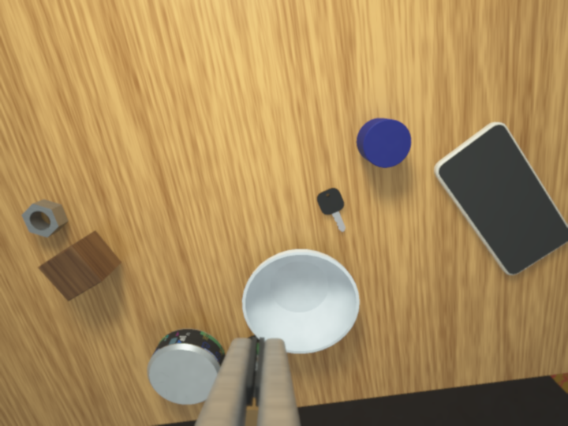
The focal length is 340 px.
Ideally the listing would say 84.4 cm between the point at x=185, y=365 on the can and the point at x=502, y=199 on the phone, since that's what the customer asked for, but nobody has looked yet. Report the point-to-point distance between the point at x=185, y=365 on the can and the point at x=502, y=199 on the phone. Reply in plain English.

Between the point at x=185, y=365 on the can and the point at x=502, y=199 on the phone, the distance is 37.9 cm.

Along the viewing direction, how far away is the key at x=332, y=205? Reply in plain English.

The key at x=332, y=205 sits 35 cm from the camera.

